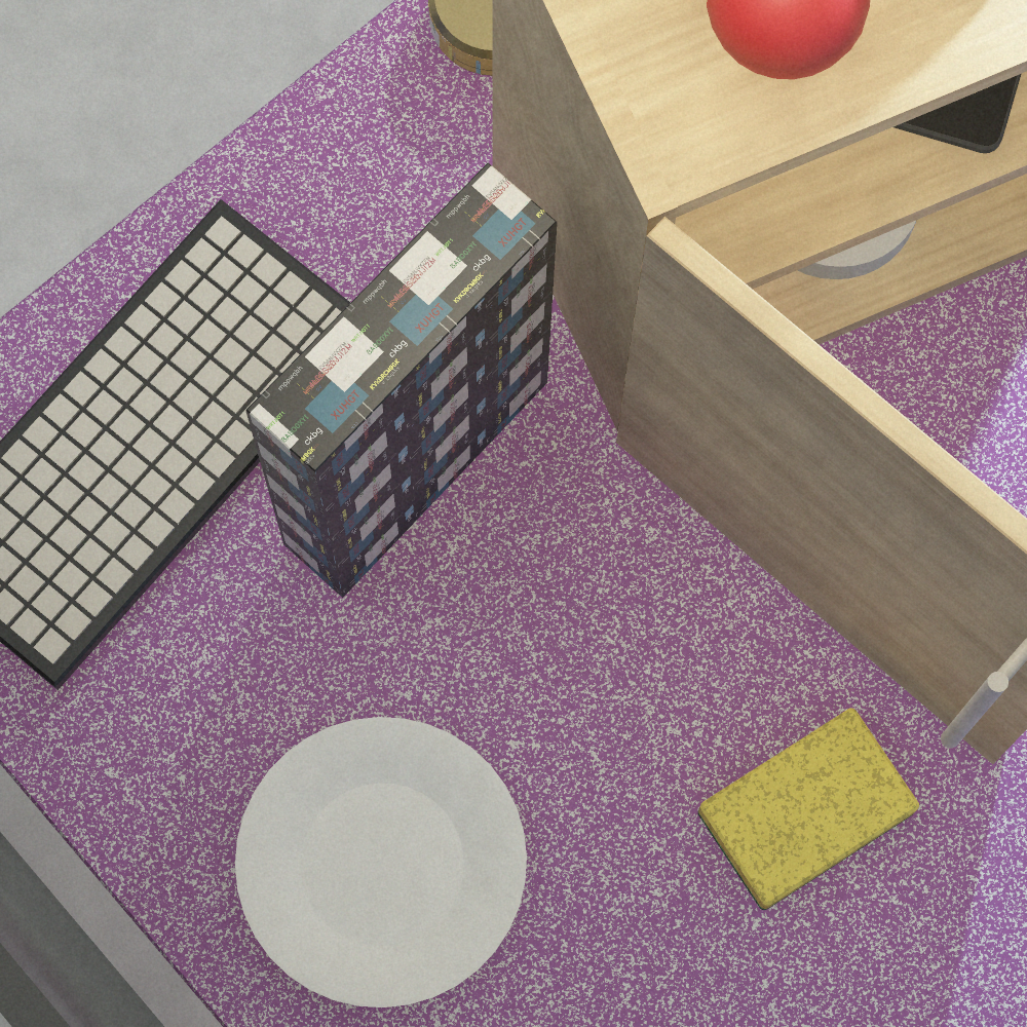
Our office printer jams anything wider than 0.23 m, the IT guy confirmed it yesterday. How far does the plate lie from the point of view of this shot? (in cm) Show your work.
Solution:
Real size: about 17.2 cm
Edge pixels: (278, 965), (483, 759)
Apparent size = sqrt((483 - 278)^2 + (965 - 759)^2) = 291 px
Focal length: about 2930 px
Distance from the camera = focal length * real size / apparent size = 2930 * 17.2 / 291 = 173.2 cm
